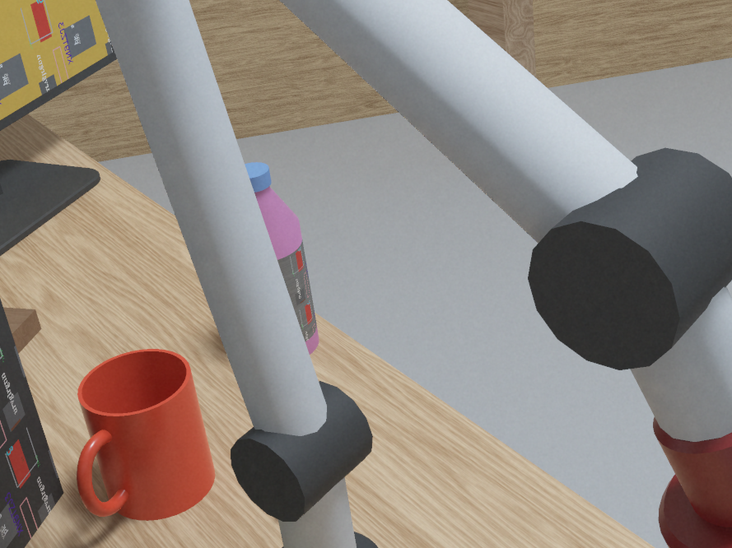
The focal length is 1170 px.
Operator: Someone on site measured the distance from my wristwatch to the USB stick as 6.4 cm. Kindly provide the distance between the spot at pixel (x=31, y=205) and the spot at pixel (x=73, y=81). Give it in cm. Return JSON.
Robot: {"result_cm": 19.3}
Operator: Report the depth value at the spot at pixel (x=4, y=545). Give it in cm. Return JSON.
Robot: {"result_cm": 81.9}
